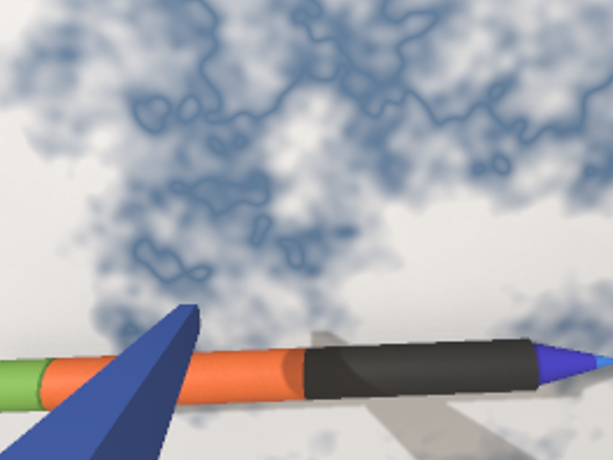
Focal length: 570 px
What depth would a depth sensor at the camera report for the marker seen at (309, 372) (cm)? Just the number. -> 13.5
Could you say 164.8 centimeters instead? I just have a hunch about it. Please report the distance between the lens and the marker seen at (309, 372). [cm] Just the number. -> 13.5
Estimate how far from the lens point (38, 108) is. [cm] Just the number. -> 12.5
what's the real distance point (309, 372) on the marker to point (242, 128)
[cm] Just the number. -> 5.6
